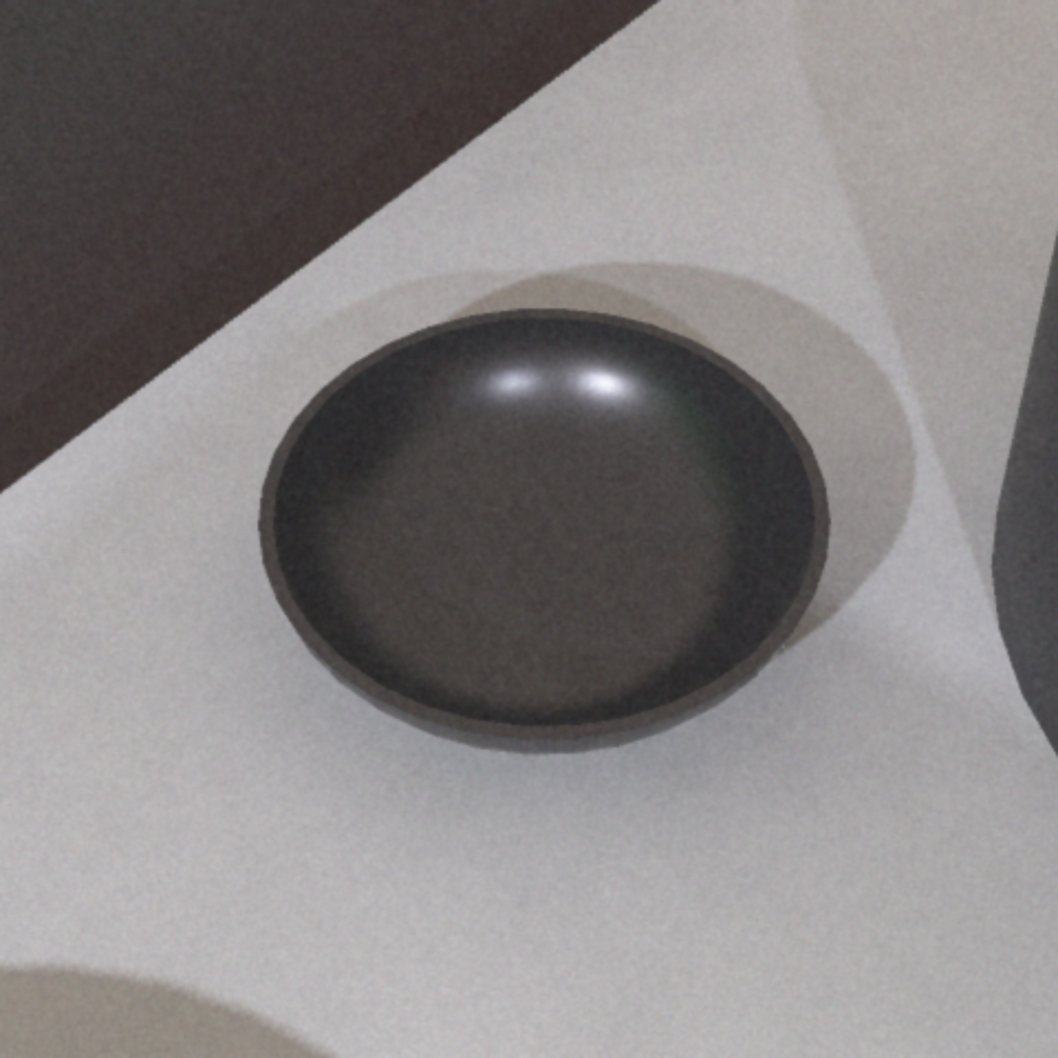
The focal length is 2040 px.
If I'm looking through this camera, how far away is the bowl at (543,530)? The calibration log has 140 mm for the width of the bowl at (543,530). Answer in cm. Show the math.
Physical size = 14.0 cm (your figure)
Opposite edges: (258, 531), (829, 531)
Size in pixels = 829 - 258 = 571 px
Depth = focal length * physical size / size in pixels = 2040 * 14.0 / 571 = 50.0 cm
